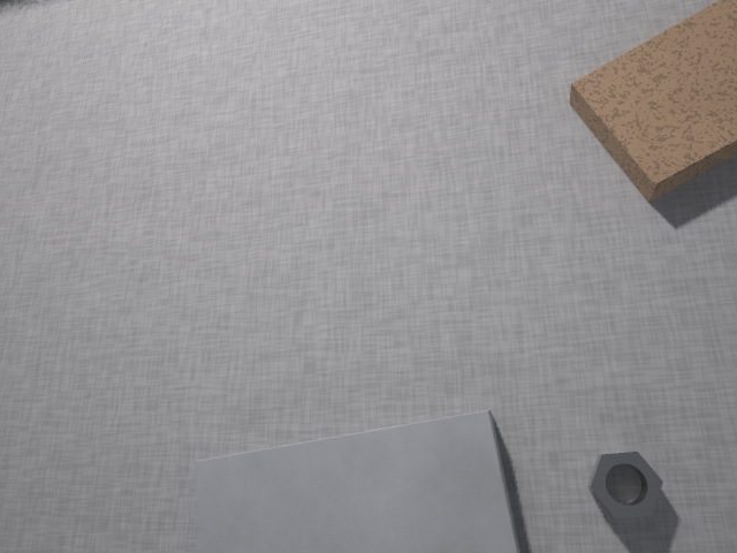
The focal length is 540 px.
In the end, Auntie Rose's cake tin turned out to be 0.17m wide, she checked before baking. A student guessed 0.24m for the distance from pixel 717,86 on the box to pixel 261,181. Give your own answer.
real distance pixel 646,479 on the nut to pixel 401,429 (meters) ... 0.13
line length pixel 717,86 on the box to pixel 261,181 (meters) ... 0.33
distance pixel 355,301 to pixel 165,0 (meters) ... 0.38
